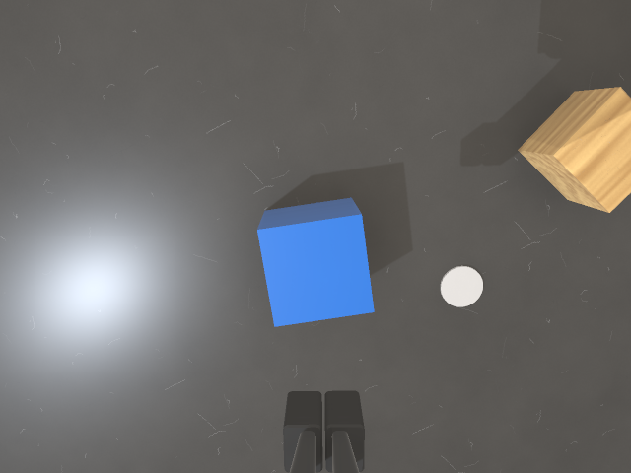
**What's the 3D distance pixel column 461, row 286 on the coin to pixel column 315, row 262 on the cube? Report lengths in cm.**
10.4cm

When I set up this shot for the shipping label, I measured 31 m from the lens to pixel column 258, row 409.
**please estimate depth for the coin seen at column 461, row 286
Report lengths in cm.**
29.5cm

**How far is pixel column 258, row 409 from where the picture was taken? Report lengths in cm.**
I think there's been a mix-up: it looks like 31.3cm, not 31 m.

